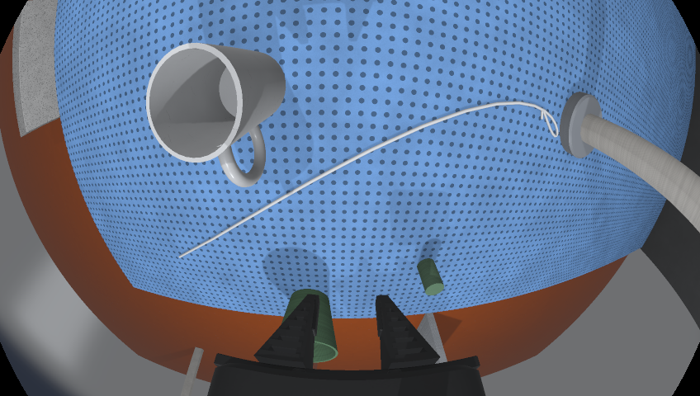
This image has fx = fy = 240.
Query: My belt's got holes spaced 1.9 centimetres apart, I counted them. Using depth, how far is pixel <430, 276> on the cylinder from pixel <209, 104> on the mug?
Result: 30.3 centimetres
